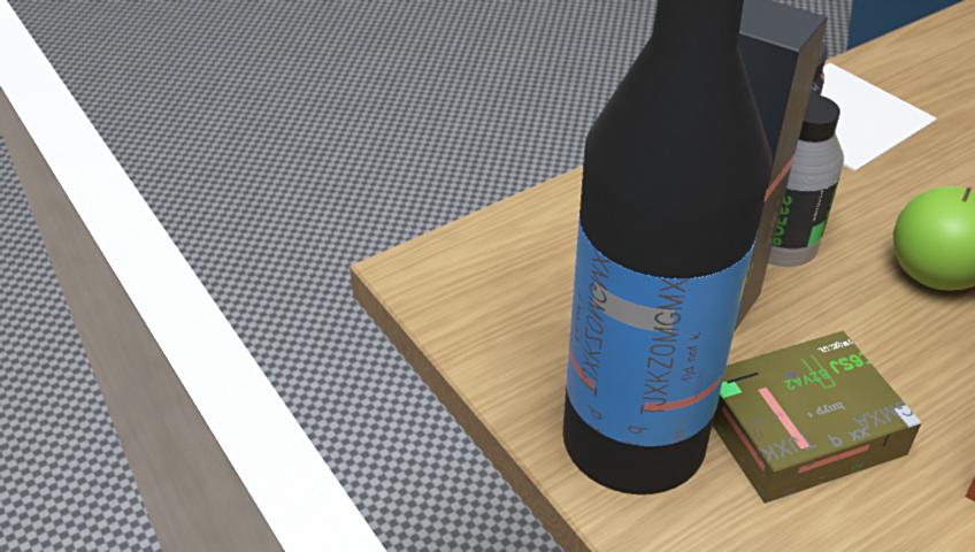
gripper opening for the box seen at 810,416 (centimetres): 9
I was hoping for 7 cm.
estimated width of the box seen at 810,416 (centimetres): 9
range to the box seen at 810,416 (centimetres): 54
